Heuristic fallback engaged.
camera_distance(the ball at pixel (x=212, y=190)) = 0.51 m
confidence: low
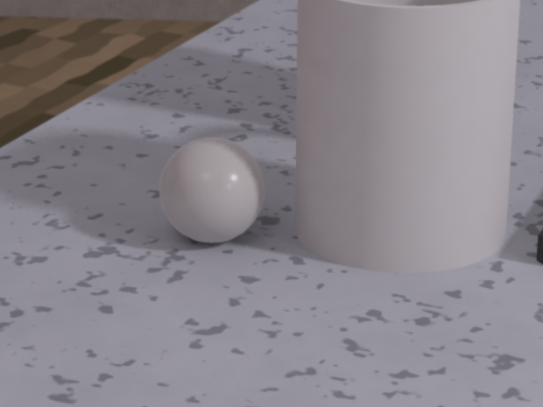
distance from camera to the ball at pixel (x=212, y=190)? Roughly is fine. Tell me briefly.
About 0.66 m from the camera.
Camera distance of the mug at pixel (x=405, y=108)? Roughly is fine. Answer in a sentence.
I'd say 0.63 m.
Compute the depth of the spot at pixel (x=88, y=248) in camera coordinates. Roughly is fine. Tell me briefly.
Roughly 0.67 m.
